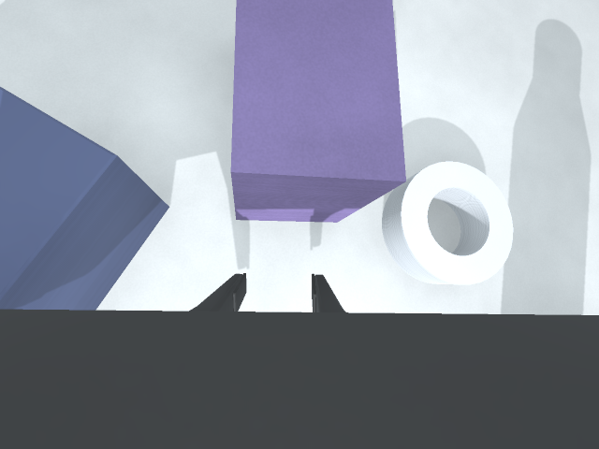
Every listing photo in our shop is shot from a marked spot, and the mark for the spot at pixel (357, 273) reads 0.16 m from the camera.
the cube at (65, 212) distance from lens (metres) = 0.08
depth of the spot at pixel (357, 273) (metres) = 0.16
